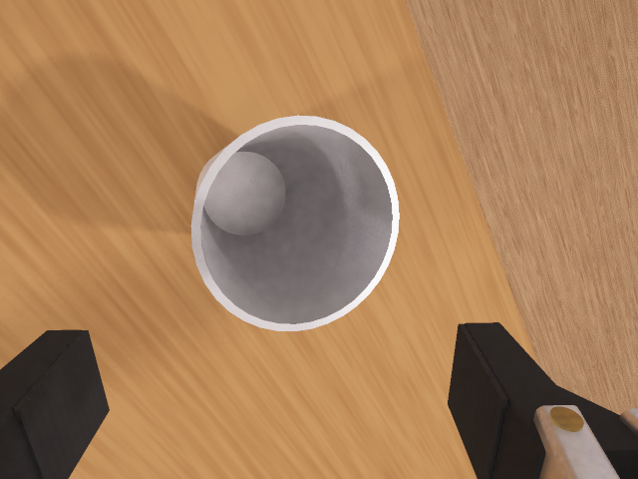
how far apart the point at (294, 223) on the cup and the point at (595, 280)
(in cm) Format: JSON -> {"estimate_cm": 160.4}
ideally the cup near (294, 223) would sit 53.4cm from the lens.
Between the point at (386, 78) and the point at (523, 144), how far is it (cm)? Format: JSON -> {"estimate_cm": 111.2}
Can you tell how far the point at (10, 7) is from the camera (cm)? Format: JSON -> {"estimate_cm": 19}
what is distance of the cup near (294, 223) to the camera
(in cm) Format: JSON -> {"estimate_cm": 23.7}
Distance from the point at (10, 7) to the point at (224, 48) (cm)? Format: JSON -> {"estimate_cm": 9.8}
